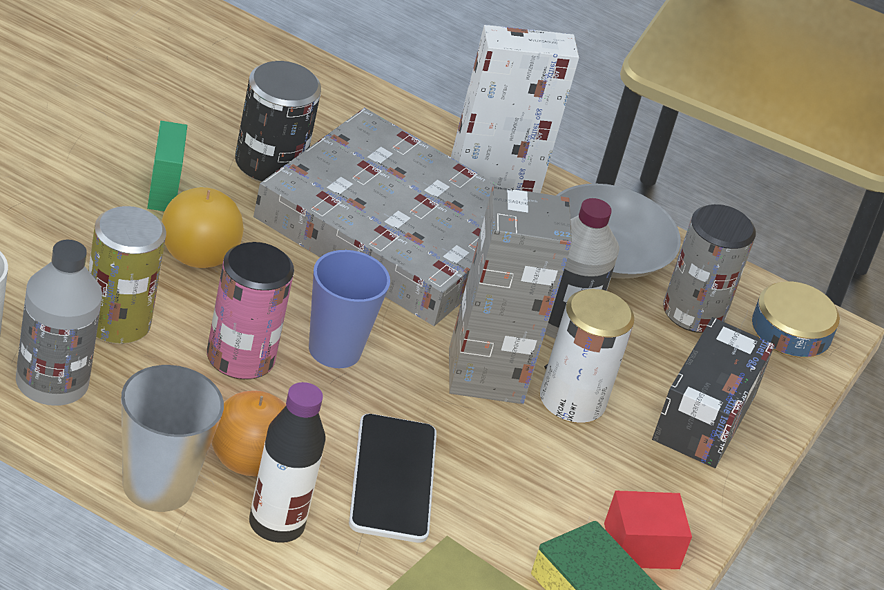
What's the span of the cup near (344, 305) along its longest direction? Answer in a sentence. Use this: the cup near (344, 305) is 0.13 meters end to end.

Along its longest axis, the cup near (344, 305) measures 0.13 meters.

